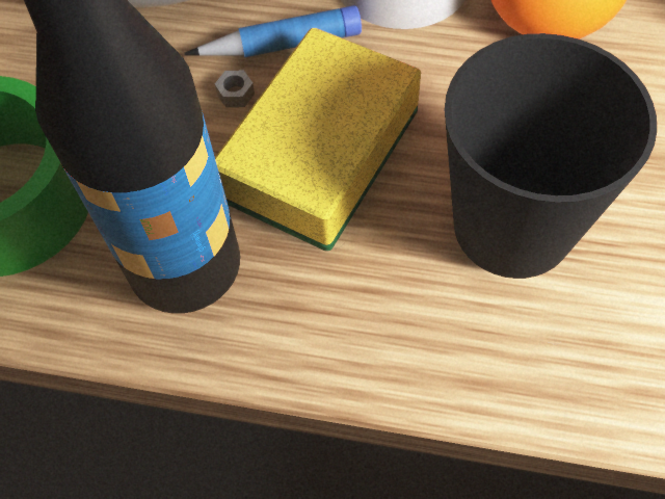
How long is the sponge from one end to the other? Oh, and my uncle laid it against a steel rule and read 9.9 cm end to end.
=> 9.9 cm
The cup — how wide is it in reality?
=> approx. 9.8 cm
